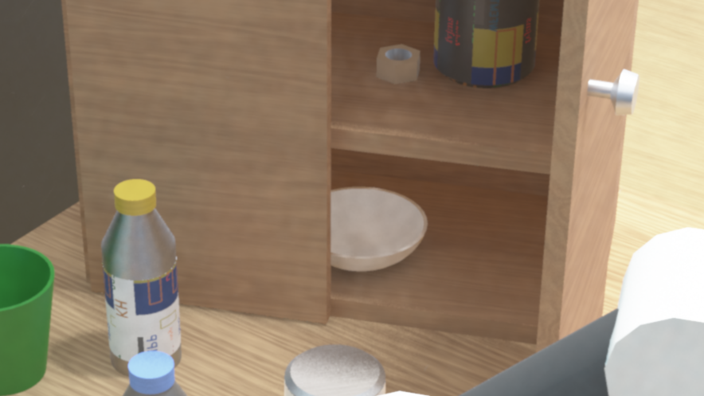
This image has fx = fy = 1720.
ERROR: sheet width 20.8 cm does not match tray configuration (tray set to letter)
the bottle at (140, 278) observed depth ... 125.8 cm
